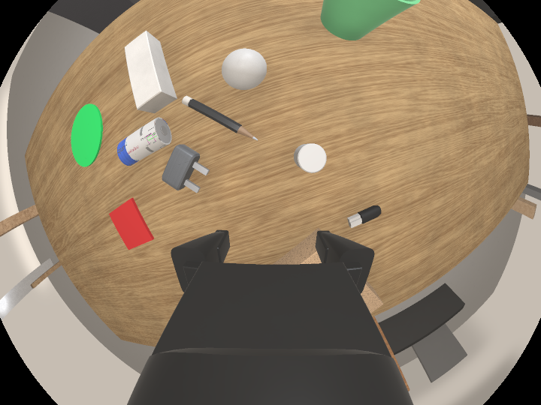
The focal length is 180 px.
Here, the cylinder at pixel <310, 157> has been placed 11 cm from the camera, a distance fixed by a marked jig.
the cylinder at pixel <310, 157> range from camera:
11 cm.
